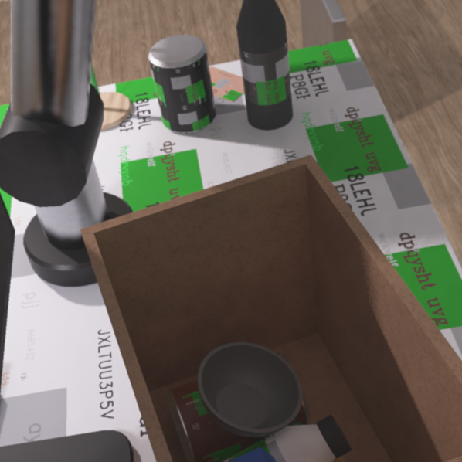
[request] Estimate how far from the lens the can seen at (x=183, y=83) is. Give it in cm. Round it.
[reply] 106
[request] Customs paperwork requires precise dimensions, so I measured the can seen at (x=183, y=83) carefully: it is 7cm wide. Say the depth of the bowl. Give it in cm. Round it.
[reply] 66
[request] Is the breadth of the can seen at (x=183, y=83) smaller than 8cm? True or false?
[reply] true
